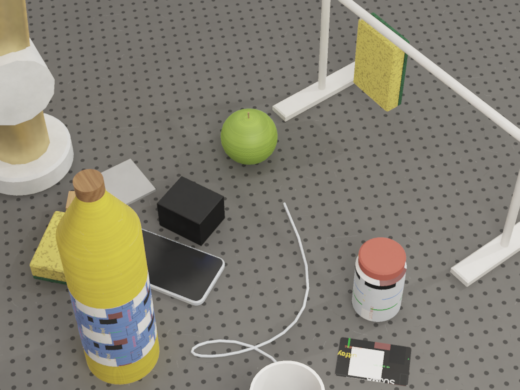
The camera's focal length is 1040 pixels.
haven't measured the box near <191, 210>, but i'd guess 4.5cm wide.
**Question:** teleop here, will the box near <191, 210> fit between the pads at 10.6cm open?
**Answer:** Yep.

